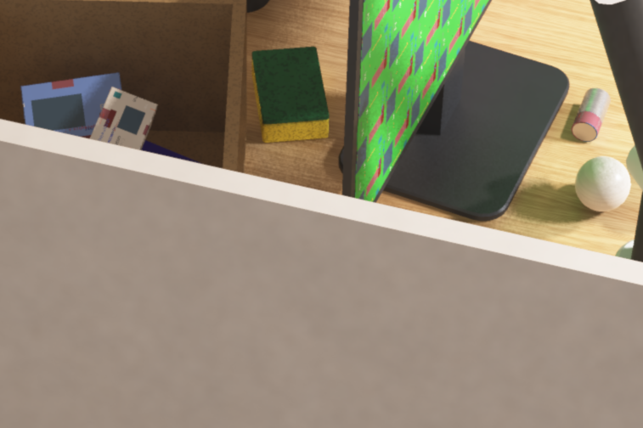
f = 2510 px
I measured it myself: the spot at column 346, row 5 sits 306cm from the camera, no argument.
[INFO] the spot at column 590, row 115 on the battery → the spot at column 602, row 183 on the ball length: 13cm.
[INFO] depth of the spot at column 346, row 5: 306cm.
